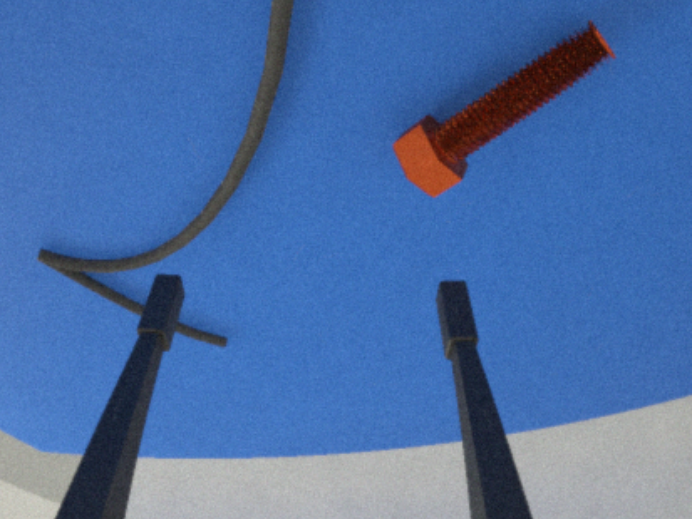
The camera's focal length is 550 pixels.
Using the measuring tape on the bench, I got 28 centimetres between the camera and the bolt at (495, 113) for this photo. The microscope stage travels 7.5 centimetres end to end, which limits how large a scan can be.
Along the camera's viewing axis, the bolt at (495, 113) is 28 centimetres out.
